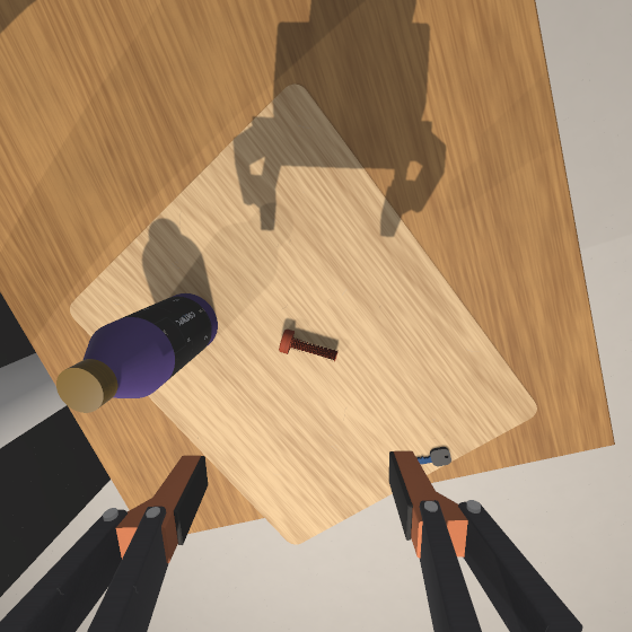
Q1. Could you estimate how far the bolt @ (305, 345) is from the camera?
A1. 12.5in

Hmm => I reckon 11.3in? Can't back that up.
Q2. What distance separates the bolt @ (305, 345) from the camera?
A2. 12.5in

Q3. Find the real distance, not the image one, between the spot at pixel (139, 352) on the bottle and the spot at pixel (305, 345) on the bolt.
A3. 5.5in

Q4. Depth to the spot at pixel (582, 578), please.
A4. 44.3in

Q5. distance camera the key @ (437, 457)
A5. 13.6in

